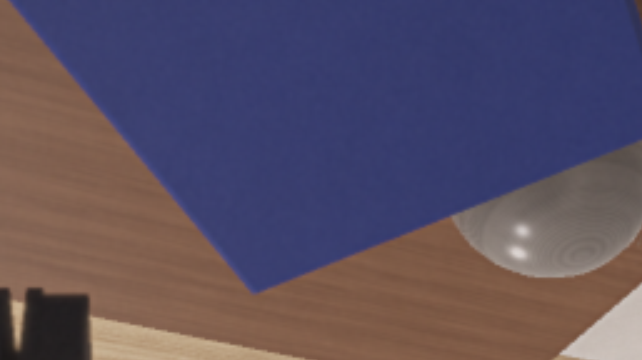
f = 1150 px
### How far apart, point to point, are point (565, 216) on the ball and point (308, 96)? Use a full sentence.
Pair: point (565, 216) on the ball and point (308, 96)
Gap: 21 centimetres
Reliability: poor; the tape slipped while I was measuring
Measured in 3D, the distance from point (565, 216) on the ball to point (308, 96) is 11.5 centimetres.

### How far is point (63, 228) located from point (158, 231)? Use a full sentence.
The vector from point (63, 228) to point (158, 231) has a length of 2.3 centimetres.

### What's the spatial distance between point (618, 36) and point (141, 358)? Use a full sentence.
As the crow flies, point (618, 36) to point (141, 358) is 187.2 centimetres.

